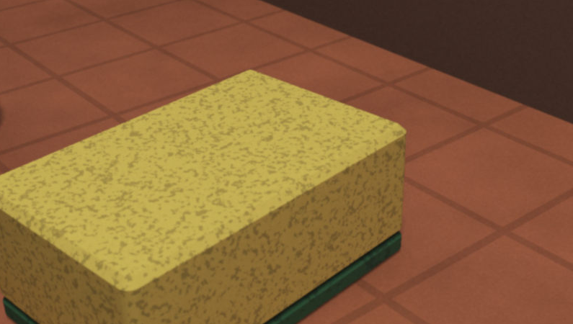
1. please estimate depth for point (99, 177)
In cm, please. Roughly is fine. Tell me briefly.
Seen from the camera, point (99, 177) lies at a depth of 21 cm.
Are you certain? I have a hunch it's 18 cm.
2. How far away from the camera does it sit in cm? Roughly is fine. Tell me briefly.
Seen from the camera, point (99, 177) lies at a depth of 21 cm.
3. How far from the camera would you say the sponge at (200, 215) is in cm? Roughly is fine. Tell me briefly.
The sponge at (200, 215) is at a depth of 20 cm.
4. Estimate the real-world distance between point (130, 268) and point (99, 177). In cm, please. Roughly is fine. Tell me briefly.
In the real scene, point (130, 268) and point (99, 177) are separated by 4 cm, point to point.
